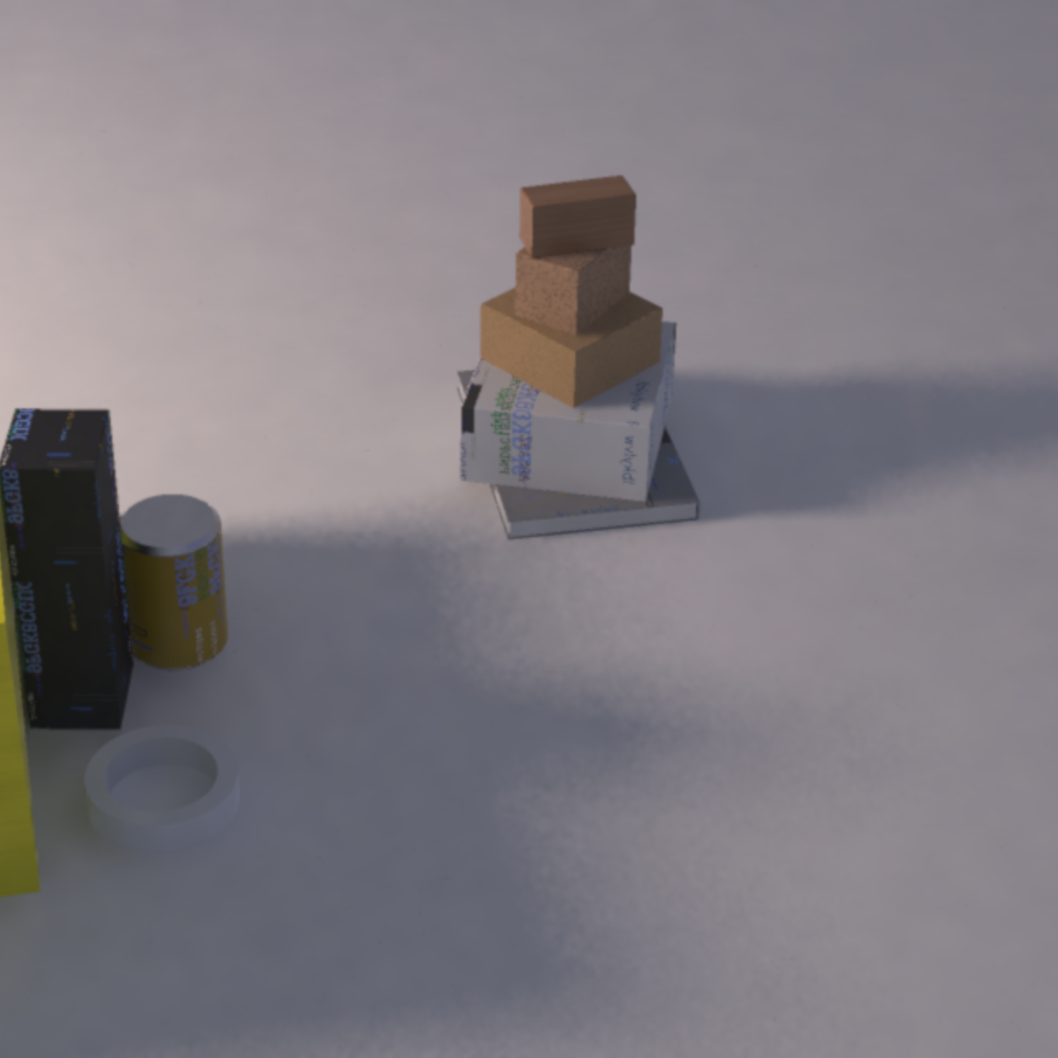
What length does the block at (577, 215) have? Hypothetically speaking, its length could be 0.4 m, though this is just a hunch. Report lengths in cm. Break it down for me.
Depth ≈ 189.3 cm
Edge pixels: (519, 223), (636, 209)
Size in pixels = √((636 - 519)² + (223 - 209)²) = 118 px
Focal length ≈ 2480 px
Actual size = depth × size in pixels / focal length = 189.3 × 118 / 2480 = 9.0 cm
